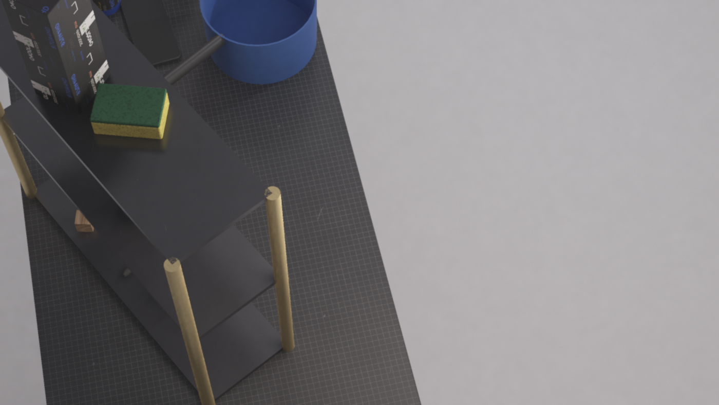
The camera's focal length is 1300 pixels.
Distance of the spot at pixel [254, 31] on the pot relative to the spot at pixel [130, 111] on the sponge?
0.72 metres.
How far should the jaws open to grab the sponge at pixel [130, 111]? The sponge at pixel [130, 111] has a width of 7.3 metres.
About 0.06 metres, going by the photo. Is 7.3 metres a typo?
